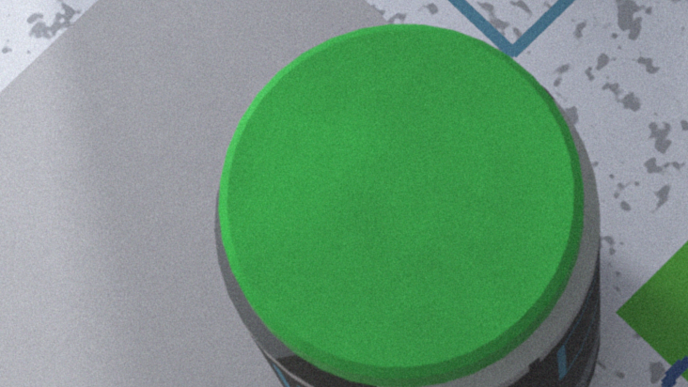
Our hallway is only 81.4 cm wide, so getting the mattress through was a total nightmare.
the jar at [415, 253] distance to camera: 57.6 cm
